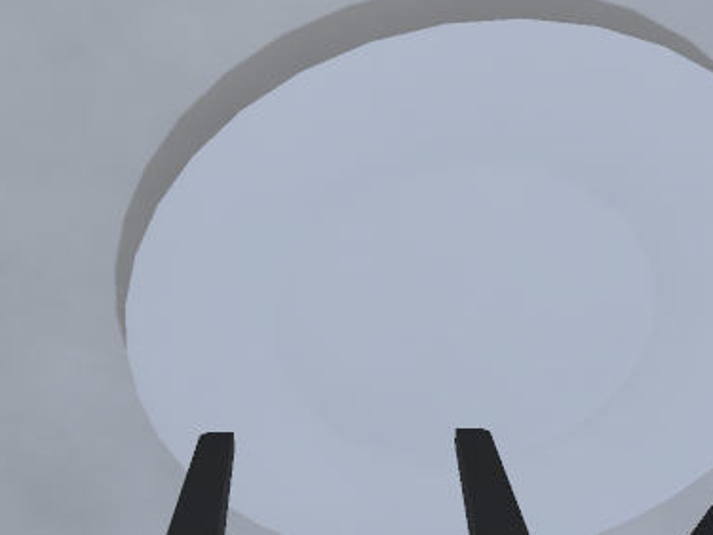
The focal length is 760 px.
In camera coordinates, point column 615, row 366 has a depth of 0.33 metres.
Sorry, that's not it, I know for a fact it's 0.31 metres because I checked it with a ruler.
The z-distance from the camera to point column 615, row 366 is 0.31 metres.
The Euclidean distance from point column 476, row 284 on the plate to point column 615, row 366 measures 0.073 metres.
